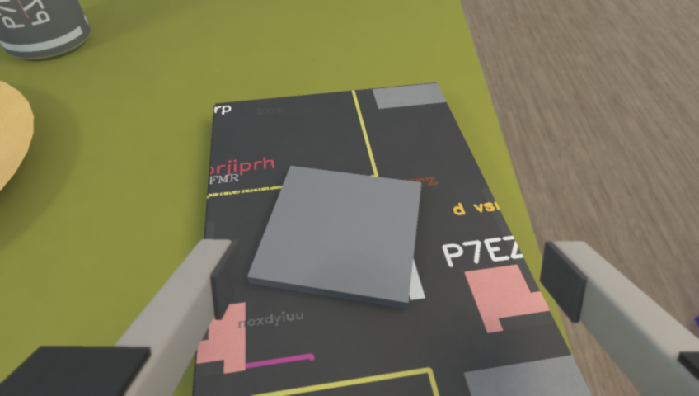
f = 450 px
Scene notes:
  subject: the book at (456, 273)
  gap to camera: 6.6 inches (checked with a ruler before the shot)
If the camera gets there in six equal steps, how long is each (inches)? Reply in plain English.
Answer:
Going by the figure you gave, it's 1.1 inches.
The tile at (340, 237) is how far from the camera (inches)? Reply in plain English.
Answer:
The tile at (340, 237) is at a depth of 6.8 inches.
